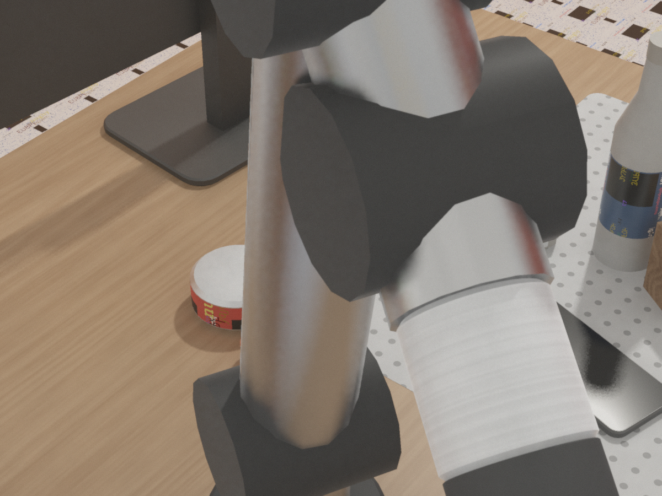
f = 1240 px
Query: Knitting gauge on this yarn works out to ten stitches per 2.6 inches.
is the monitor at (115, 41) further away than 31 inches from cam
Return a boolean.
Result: true
